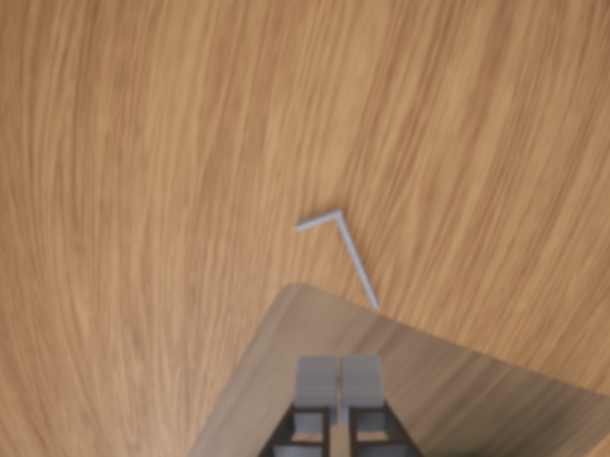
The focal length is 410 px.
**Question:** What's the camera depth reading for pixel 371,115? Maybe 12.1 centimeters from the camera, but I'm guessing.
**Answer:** About 15.3 centimeters.

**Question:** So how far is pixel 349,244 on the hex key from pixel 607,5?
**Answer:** About 15.8 centimeters.

